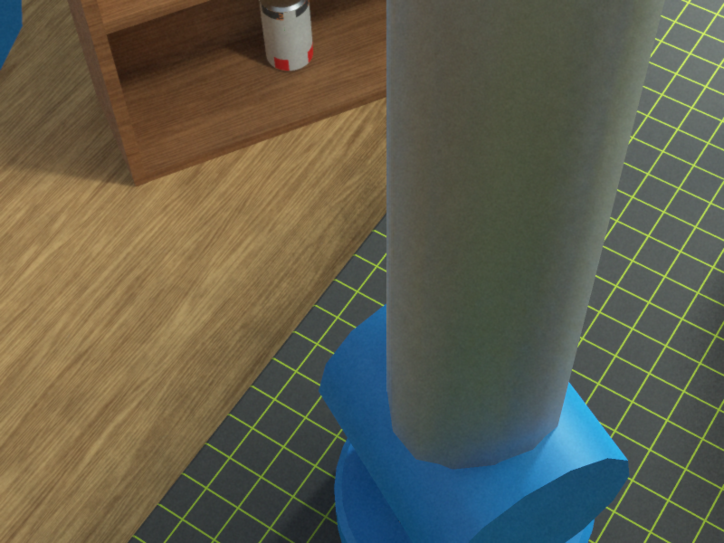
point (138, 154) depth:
162.8 cm
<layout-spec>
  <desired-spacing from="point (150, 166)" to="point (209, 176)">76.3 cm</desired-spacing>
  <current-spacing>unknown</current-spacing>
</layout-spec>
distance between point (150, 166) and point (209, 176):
7.8 cm
